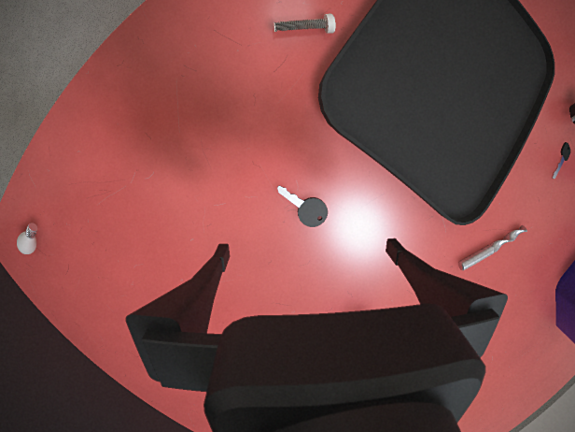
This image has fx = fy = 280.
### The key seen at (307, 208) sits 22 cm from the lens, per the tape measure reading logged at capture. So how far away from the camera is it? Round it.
22 cm

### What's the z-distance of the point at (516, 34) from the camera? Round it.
17 cm

